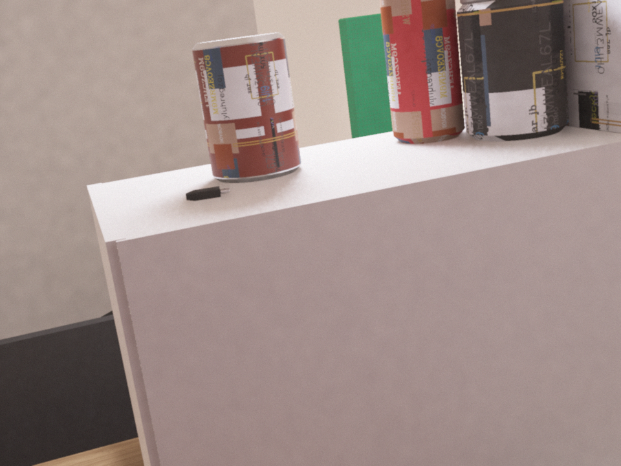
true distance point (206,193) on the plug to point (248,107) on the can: 7.7 cm
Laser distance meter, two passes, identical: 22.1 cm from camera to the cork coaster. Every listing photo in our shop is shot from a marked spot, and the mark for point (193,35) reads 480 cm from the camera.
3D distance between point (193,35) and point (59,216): 158.3 cm
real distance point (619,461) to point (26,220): 338.3 cm
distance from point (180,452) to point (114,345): 50.9 cm
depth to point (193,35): 480 cm
